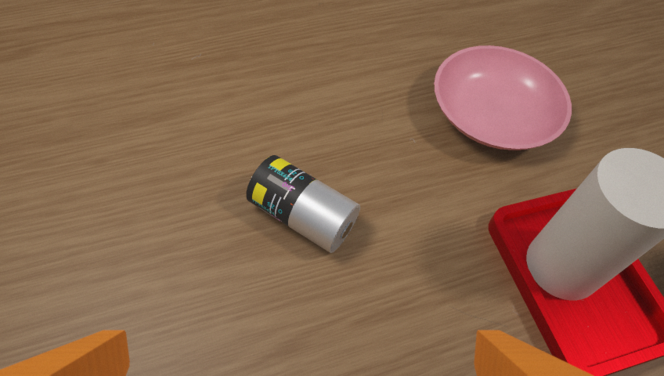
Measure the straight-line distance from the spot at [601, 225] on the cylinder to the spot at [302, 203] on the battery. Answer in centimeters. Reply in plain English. That's roughly 15.3 cm.
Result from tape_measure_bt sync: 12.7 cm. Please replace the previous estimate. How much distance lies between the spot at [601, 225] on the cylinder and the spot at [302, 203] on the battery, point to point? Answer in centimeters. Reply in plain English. According to the information above, 12.7 cm.
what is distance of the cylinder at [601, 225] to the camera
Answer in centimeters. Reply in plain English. That's 20.6 cm.
